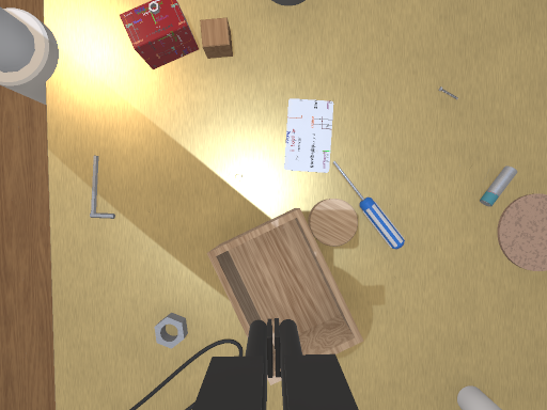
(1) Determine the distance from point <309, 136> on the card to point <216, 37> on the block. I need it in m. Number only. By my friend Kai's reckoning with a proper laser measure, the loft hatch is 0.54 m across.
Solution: 0.151
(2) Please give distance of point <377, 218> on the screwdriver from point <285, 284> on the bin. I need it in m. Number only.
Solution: 0.132
